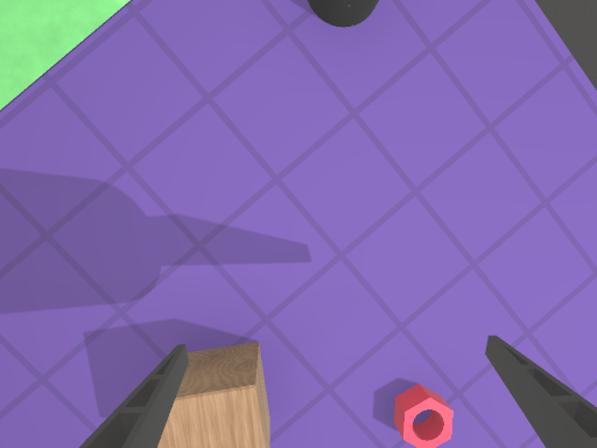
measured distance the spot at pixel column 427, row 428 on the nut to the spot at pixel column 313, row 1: 225 millimetres
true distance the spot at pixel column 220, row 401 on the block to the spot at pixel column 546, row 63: 227 millimetres
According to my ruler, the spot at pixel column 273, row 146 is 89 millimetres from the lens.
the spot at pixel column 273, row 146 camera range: 89 millimetres
